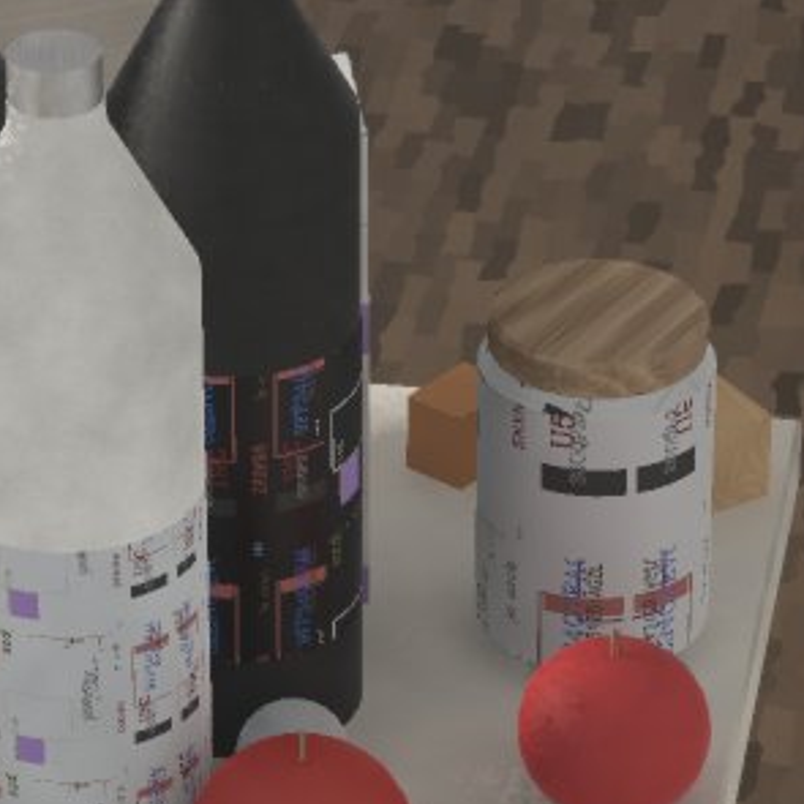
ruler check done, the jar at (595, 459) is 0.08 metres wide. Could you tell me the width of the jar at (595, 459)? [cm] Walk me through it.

Physical span ≈ 8.0 cm (as stated)
Answer: 8.0 cm
